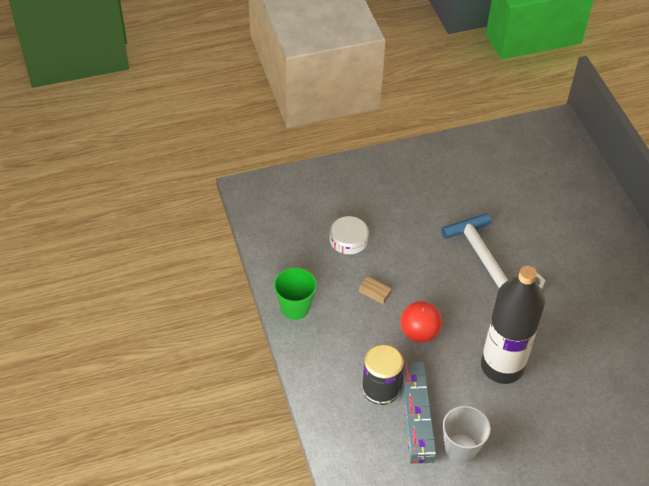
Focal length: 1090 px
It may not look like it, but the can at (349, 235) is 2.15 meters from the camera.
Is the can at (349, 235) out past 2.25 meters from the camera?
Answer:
No
